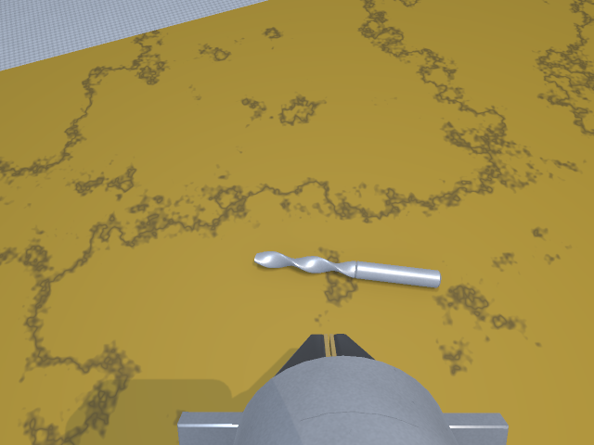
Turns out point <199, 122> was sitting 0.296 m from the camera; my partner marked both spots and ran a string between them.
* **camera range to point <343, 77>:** 0.318 m
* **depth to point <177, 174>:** 0.272 m
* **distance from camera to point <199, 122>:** 0.296 m
